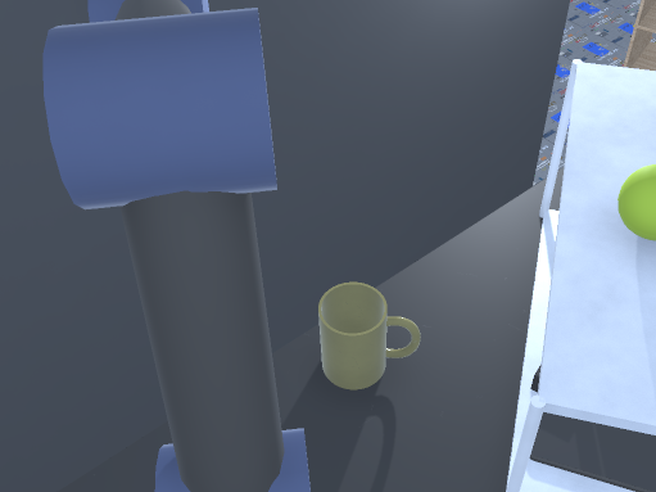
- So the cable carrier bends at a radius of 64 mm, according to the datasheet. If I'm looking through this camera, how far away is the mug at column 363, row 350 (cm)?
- Maybe 82.7 cm.
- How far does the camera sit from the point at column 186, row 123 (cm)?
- The depth is 40.2 cm.
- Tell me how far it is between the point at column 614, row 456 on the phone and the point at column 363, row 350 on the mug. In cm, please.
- It's about 26.9 cm.
